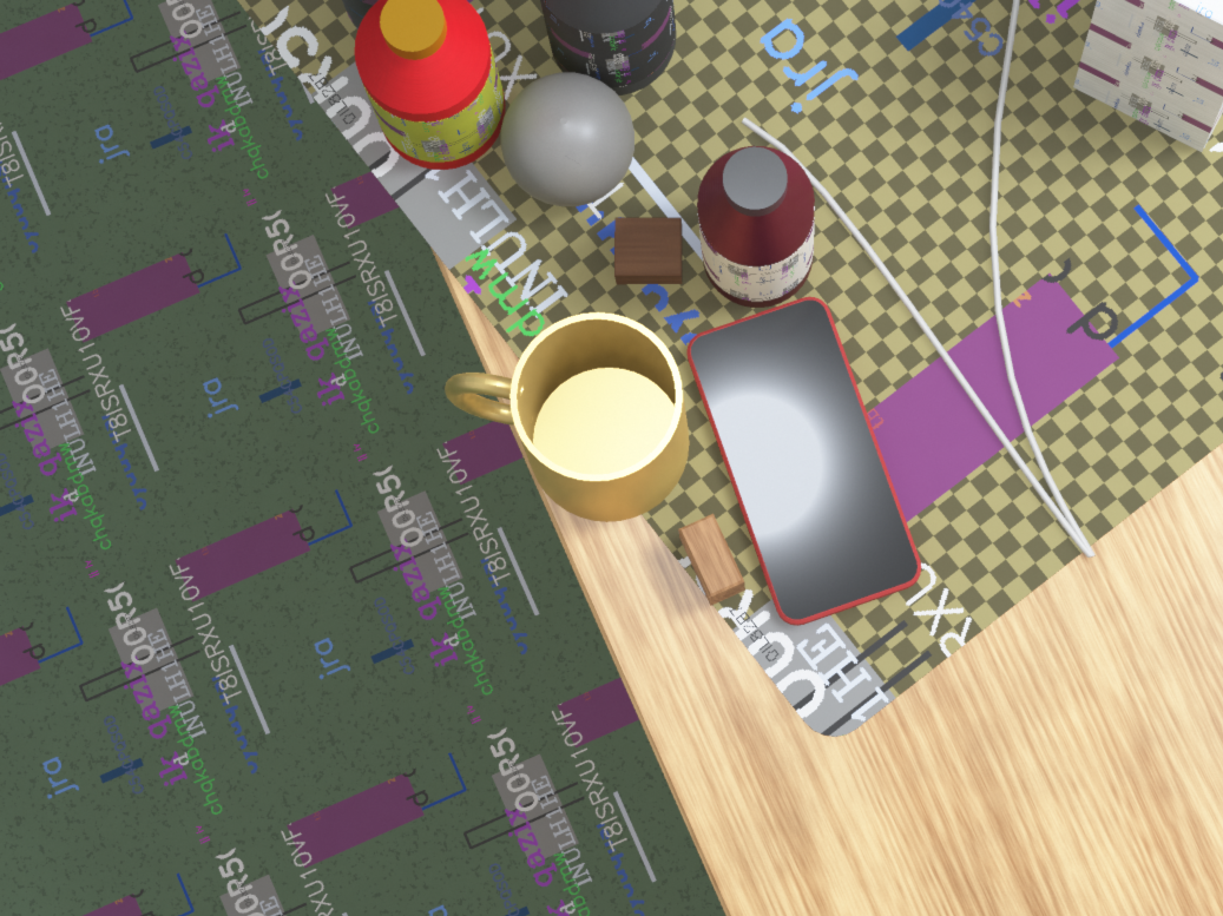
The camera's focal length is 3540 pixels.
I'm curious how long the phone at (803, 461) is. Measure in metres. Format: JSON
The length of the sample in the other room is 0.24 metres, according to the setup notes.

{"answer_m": 0.16}

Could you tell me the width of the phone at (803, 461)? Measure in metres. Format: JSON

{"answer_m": 0.07}

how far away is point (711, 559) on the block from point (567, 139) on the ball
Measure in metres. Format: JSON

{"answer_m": 0.22}

